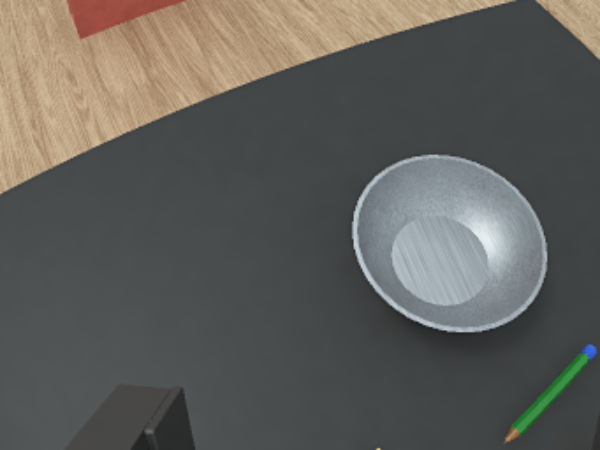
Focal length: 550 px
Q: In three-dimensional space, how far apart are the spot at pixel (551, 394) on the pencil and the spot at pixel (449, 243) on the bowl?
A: About 5 inches.
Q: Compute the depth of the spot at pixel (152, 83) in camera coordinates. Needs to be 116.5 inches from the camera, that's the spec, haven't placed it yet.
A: About 61.9 inches.
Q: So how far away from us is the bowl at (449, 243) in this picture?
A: About 14.6 inches.
